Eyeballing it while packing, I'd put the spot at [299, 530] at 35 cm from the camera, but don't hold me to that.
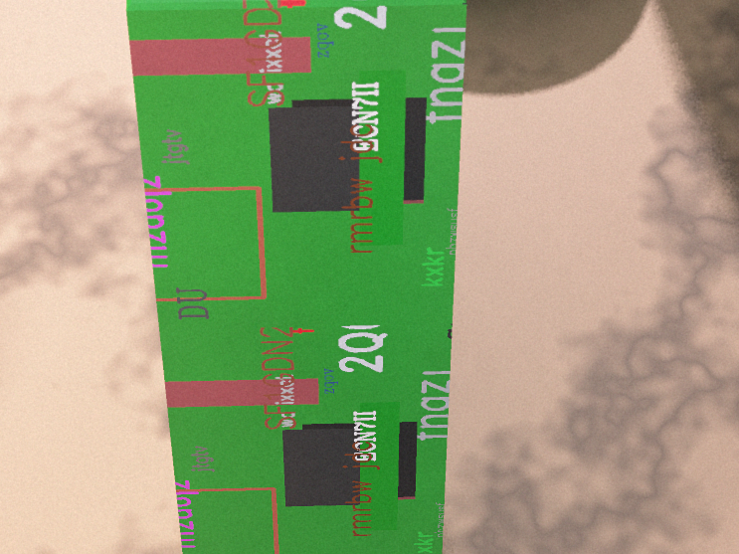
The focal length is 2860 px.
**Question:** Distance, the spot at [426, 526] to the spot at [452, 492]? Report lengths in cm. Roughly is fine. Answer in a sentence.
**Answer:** I'd say 16 cm.

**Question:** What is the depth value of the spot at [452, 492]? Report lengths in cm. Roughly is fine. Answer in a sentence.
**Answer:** It's 72 cm away.

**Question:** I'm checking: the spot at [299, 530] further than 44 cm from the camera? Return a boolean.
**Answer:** True

